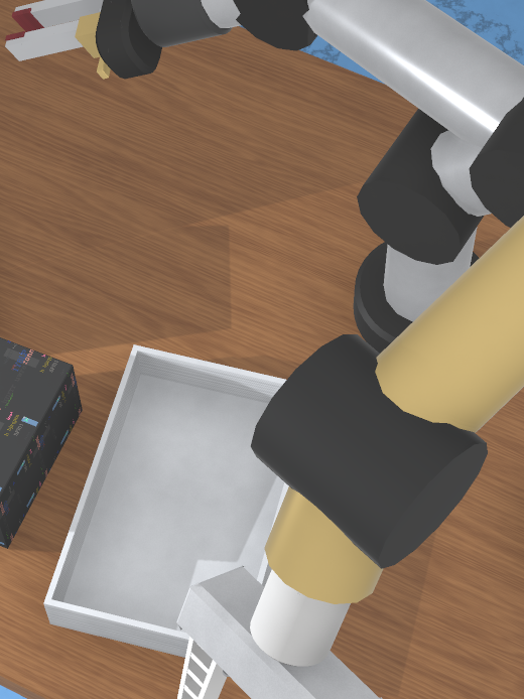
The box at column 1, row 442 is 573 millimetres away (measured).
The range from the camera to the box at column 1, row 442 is 573 millimetres.
